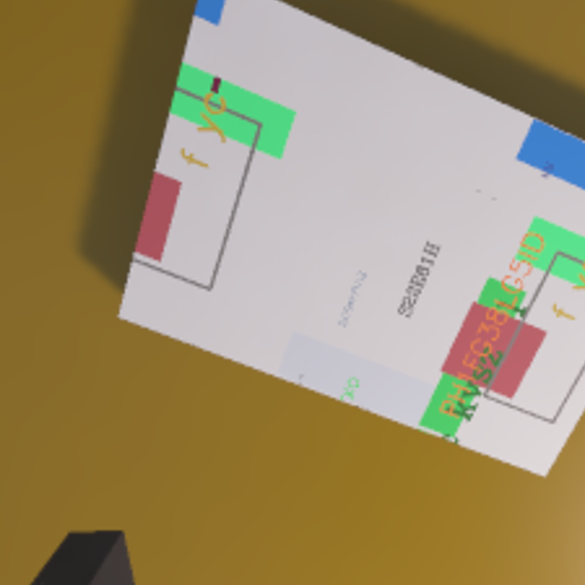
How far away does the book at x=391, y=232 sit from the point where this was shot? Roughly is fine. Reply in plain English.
The camera is separated from the book at x=391, y=232 by 33 centimeters.

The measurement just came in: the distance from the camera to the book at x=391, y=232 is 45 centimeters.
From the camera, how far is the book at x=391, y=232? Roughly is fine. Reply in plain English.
The z-distance from the camera to the book at x=391, y=232 is 45 centimeters.

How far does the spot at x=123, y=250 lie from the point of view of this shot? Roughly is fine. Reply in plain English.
The spot at x=123, y=250 has a depth from the camera of 52 centimeters.

